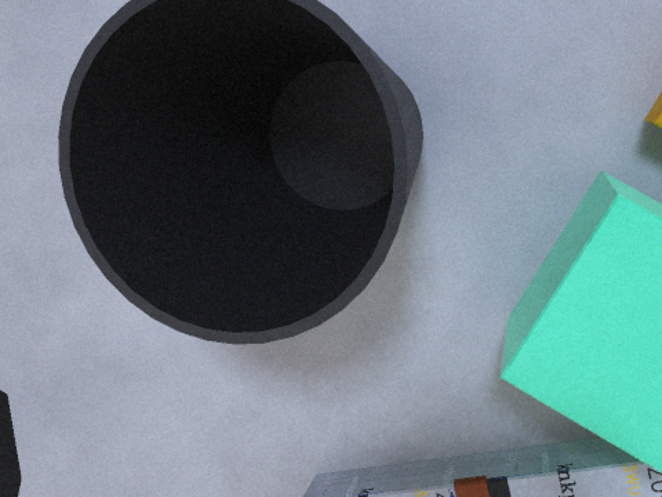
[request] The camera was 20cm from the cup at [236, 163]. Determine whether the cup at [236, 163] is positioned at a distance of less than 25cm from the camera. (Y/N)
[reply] Y
